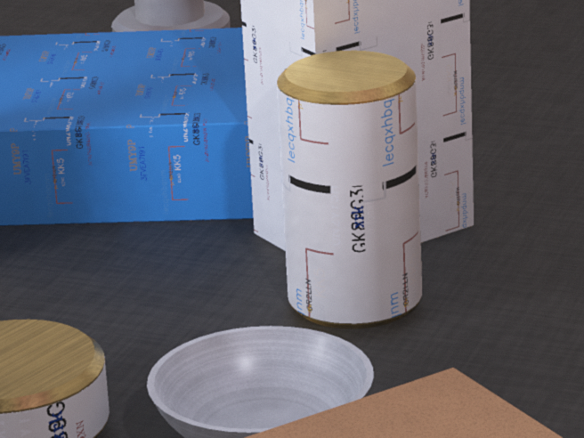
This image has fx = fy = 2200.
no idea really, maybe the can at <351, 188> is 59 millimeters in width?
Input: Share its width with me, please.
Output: The can at <351, 188>: about 65 millimeters.
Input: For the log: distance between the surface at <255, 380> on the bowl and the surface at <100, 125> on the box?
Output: Estimated: 231 millimeters.
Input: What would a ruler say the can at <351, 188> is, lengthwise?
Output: 133 millimeters end to end.
